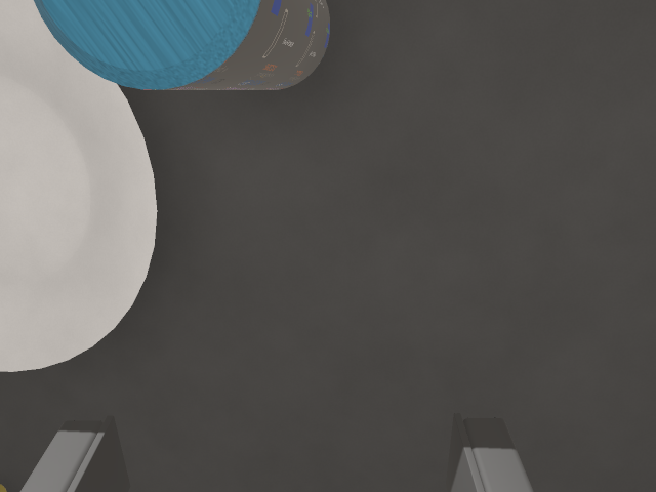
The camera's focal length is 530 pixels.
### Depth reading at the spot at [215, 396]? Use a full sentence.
The camera sees the spot at [215, 396] at a depth of 0.292 m.

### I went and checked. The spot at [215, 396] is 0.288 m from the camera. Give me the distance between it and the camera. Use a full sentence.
The distance between the lens and the spot at [215, 396] is 0.288 m.

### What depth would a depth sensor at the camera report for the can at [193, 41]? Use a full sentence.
In camera coordinates, the can at [193, 41] has a depth of 0.11 m.

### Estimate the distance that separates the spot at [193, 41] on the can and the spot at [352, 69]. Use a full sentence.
As the crow flies, the spot at [193, 41] on the can to the spot at [352, 69] is 0.134 m.

